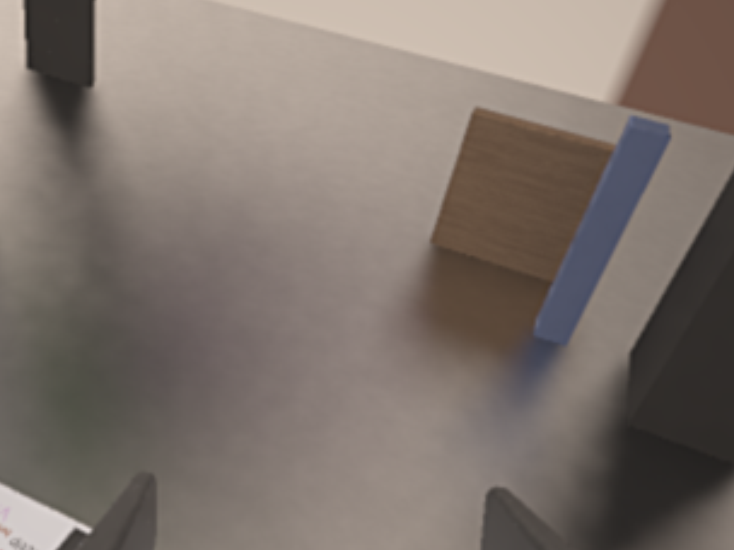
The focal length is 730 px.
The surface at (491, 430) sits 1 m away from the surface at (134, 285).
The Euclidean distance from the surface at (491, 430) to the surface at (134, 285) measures 1 m.
